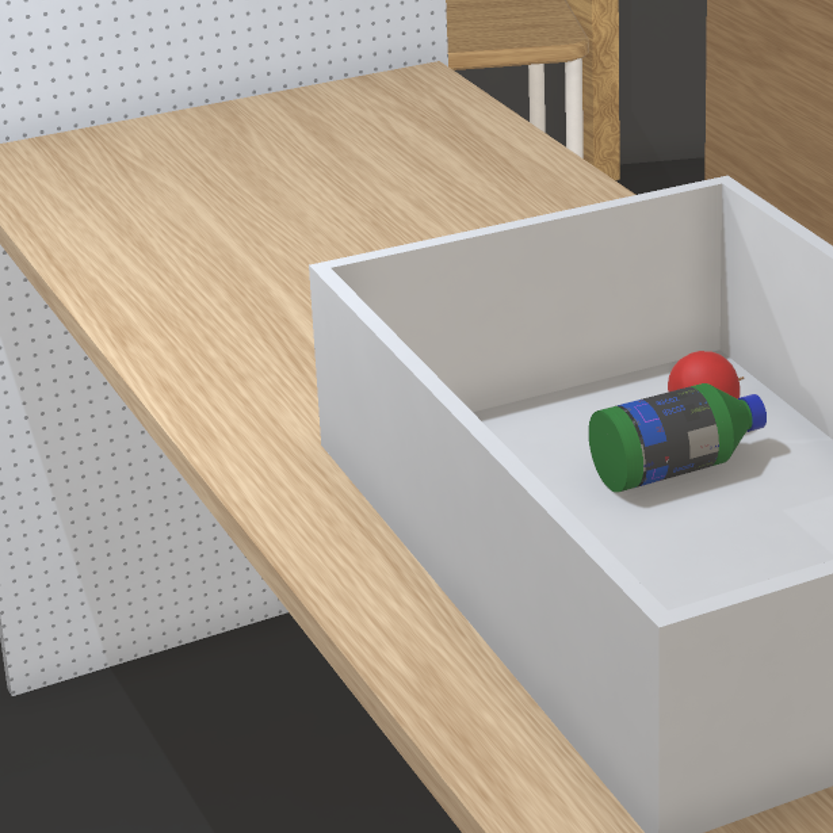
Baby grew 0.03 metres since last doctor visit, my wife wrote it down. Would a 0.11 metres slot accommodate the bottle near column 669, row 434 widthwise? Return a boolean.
true
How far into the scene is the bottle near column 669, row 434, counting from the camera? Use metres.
1.84 metres
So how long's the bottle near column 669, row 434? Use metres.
0.15 metres
